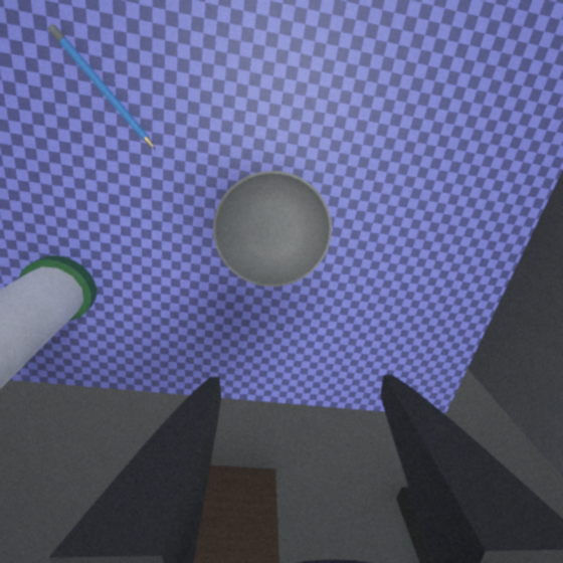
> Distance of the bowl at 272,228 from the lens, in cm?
roughly 42.6 cm
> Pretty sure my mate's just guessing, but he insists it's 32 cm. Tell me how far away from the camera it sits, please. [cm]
roughly 42.6 cm
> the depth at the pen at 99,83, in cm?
roughly 34.8 cm
